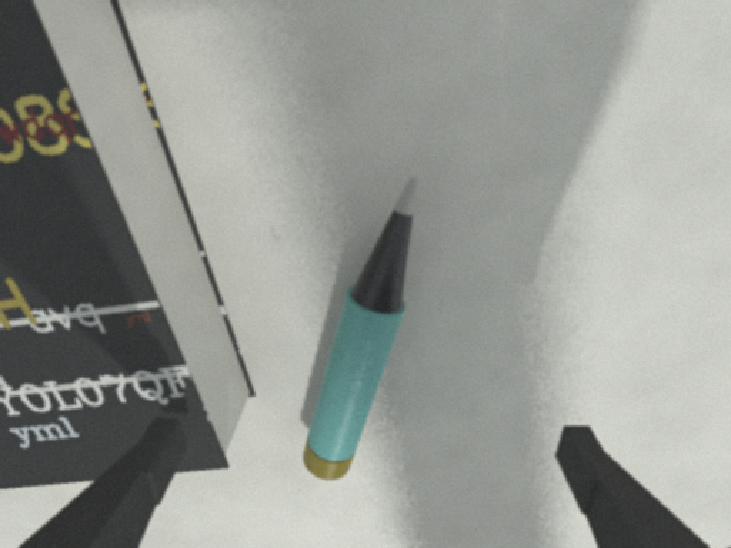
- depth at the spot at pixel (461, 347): 14.8 cm
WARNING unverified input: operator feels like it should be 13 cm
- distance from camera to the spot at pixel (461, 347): 14.8 cm
